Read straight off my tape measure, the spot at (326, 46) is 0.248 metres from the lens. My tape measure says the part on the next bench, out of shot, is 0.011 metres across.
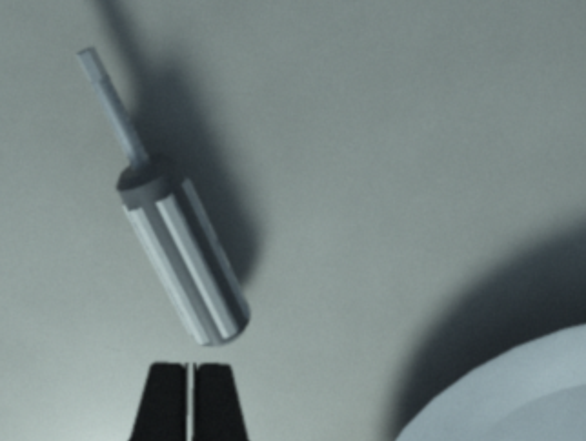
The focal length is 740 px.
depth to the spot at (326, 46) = 0.248 metres
